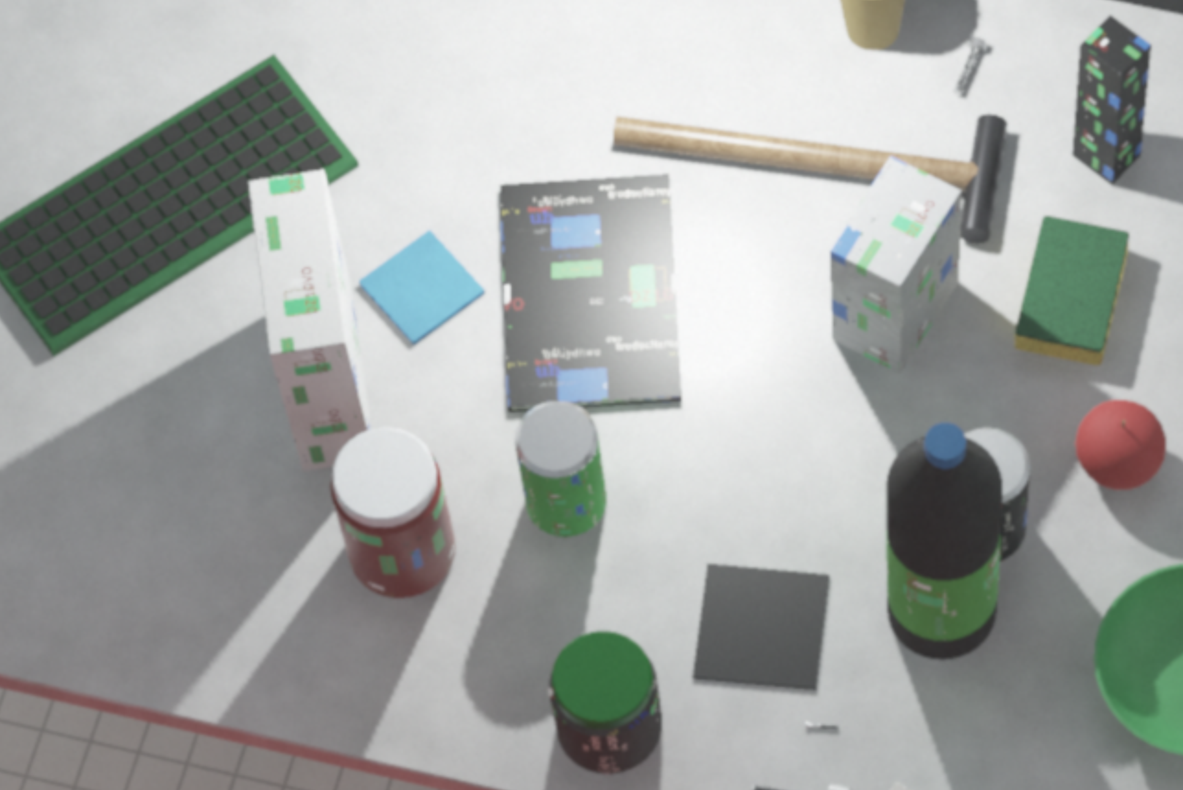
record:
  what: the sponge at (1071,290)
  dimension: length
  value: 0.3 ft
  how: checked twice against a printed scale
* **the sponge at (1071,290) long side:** 0.3 ft
